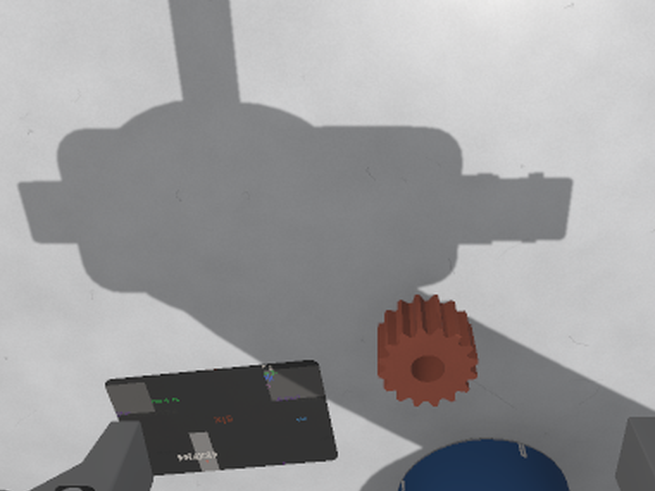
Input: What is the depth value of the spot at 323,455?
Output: 29.4 centimeters
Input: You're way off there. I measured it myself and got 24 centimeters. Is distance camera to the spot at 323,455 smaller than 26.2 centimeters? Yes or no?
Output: yes
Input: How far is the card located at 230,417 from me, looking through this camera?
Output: 23.4 centimeters
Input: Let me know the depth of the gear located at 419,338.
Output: 19.2 centimeters
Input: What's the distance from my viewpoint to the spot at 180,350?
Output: 22.1 centimeters
